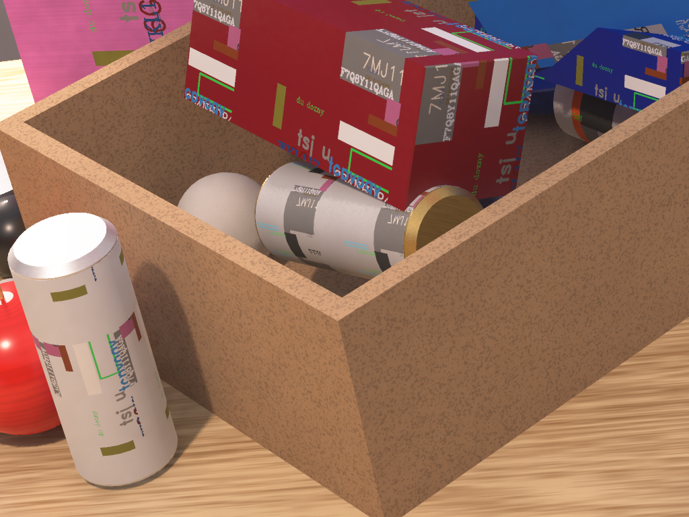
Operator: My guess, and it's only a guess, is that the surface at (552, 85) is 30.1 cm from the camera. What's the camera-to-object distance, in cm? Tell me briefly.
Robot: Around 129.6 cm.
